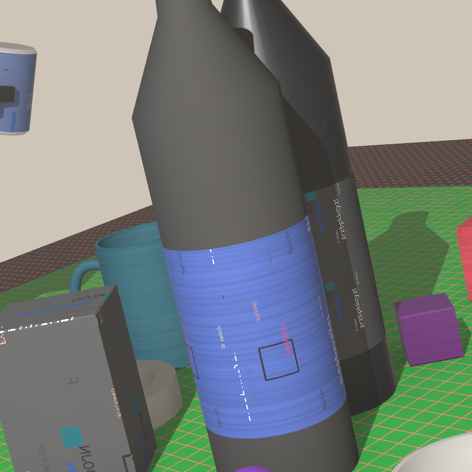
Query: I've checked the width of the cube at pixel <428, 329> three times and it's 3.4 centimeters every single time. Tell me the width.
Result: 3.4 centimeters
